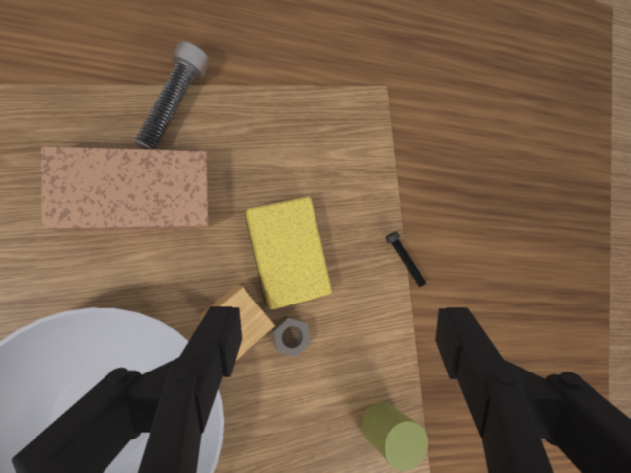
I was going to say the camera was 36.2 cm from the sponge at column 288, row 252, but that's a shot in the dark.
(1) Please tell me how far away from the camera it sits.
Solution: around 39.7 cm
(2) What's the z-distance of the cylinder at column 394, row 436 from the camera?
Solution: around 38.6 cm
